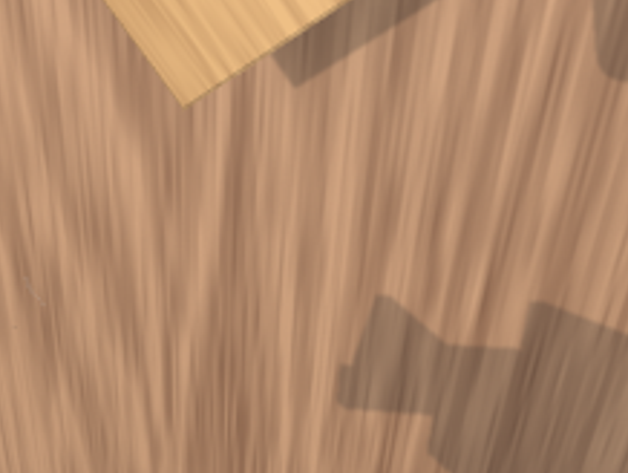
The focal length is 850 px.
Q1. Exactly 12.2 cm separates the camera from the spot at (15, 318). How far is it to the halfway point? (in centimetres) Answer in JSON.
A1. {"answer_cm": 6.1}

